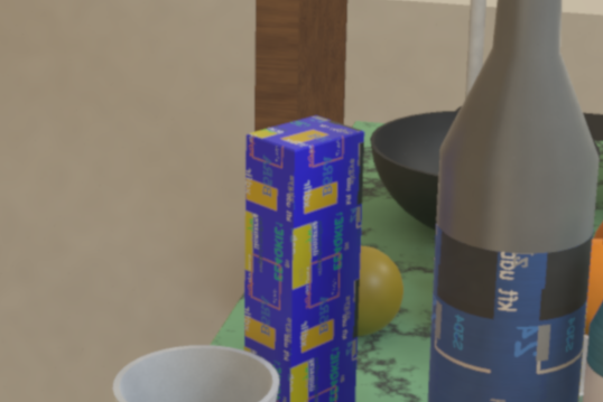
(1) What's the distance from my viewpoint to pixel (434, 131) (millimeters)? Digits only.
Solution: 1133
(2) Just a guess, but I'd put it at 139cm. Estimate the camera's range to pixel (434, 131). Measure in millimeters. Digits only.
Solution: 1133
